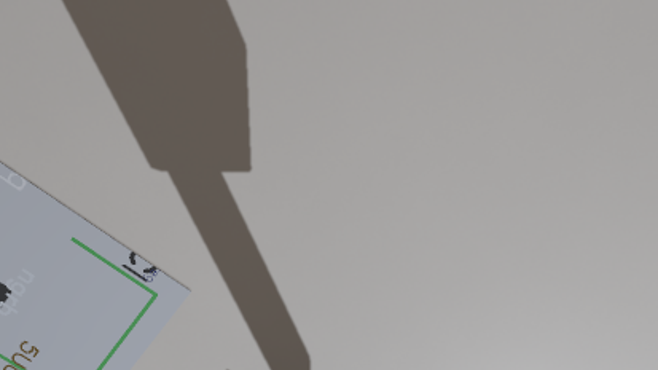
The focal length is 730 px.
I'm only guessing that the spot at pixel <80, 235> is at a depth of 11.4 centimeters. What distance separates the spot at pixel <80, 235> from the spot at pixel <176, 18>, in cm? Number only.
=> 4.9
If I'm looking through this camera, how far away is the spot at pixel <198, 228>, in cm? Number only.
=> 14.9
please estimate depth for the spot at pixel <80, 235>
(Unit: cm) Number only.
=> 15
